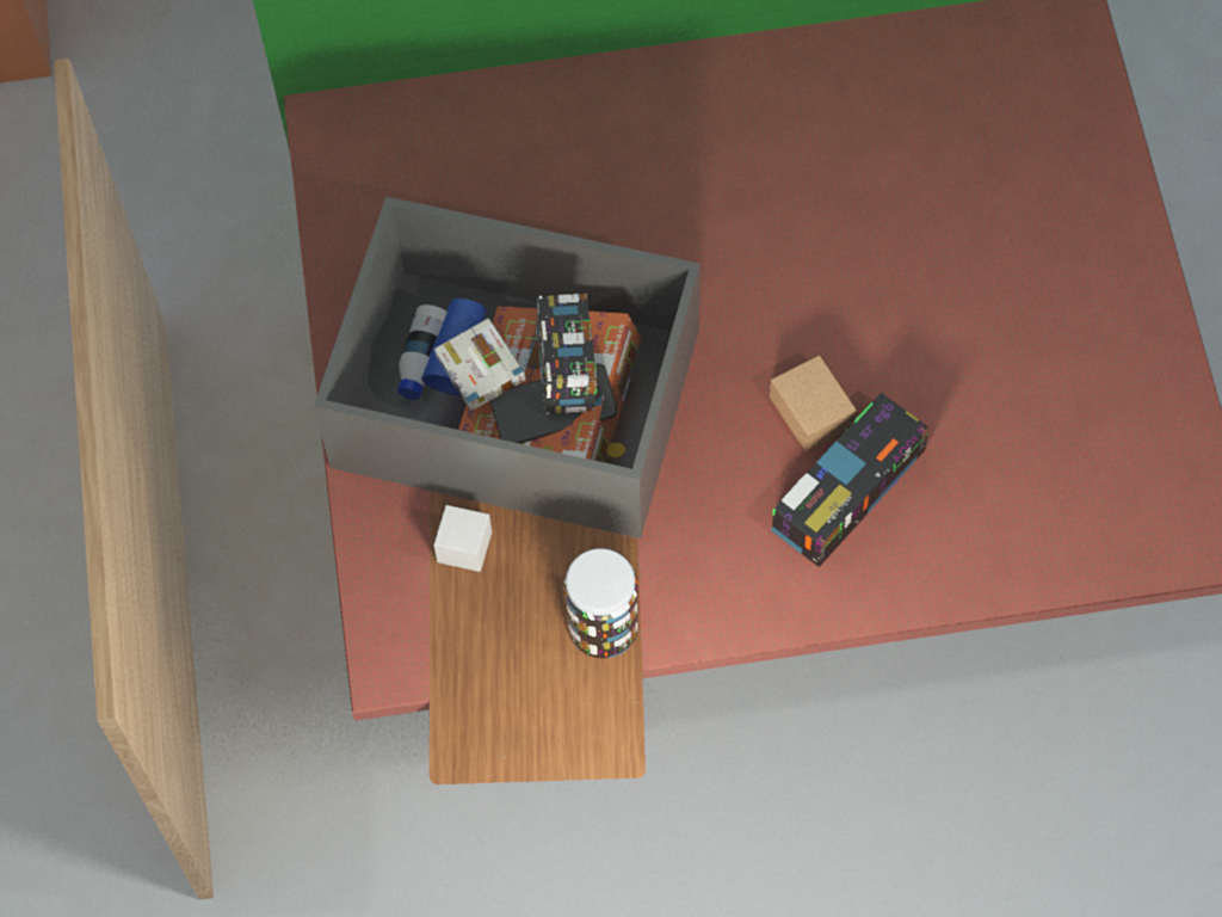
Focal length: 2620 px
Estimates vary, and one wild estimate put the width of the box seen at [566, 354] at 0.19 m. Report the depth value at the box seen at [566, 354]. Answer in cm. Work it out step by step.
True size ≈ 6.3 cm
Endpoints: (540, 356), (592, 350)
Size in pixels = √((592 - 540)² + (356 - 350)²) = 52 px
Depth = focal length · true size / size in pixels = 2620 · 6.3 / 52 = 317.4 cm
